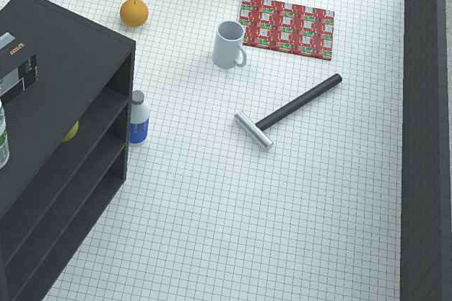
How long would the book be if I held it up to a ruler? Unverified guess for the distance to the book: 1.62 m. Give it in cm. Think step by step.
Depth: about 217.8 cm
Endpoints: (239, 19), (332, 36)
Span in the image = sqrt((332 - 239)^2 + (36 - 19)^2) = 95 px
Focal length: about 860 px
True span = depth * span in the image / focal length = 217.8 * 95 / 860 = 24.1 cm
